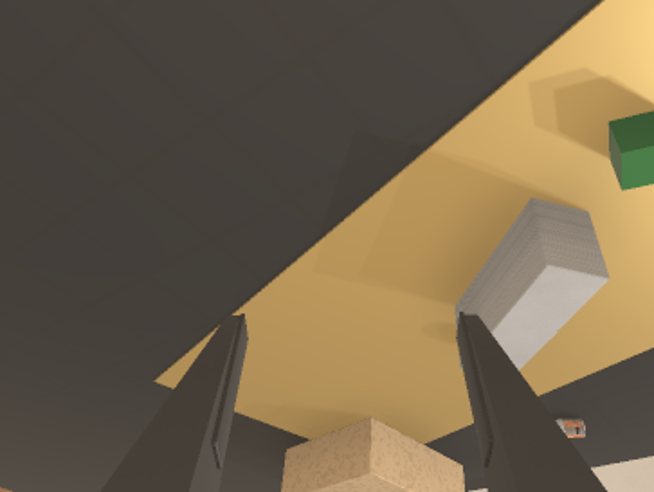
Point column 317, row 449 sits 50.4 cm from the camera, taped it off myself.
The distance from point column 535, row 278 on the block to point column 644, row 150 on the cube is 7.1 cm.
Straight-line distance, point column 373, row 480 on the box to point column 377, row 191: 26.7 cm.
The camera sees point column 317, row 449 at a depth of 50.4 cm.
